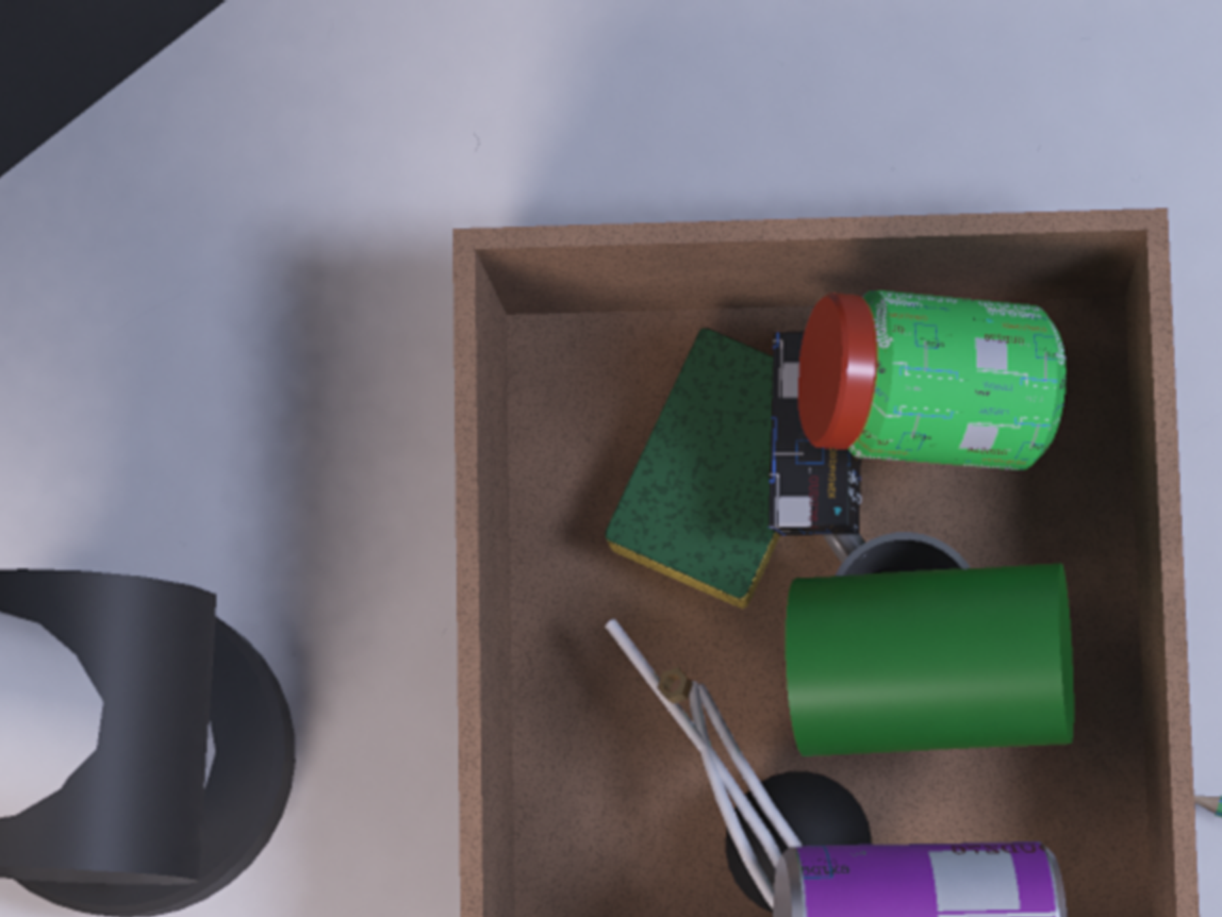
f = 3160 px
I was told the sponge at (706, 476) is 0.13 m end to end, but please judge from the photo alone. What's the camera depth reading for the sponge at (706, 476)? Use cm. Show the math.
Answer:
Actual size ≈ 10.7 cm
Edge pixels: (673, 576), (772, 358)
Size in pixels = √((772 - 673)² + (576 - 358)²) = 239 px
Distance = focal length · actual size / size in pixels = 3160 · 10.7 / 239 = 141.5 cm
